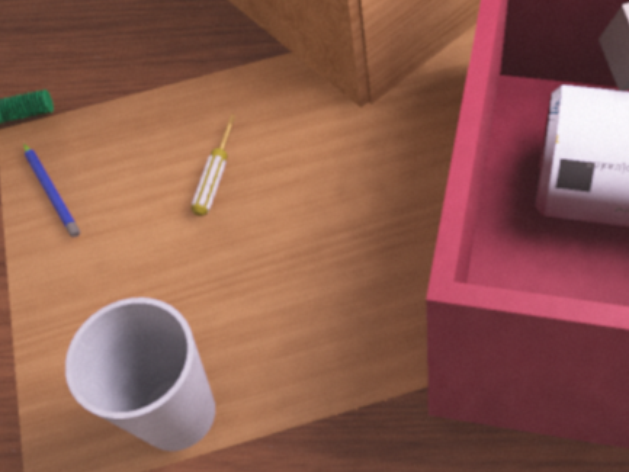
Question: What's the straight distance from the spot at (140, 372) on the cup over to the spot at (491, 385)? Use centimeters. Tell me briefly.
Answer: Roughly 22.6 cm in a straight line.

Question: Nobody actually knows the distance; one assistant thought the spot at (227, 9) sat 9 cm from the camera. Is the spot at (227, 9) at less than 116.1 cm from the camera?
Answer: Yes

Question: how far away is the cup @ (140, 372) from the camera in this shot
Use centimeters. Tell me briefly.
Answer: 54.3 cm.

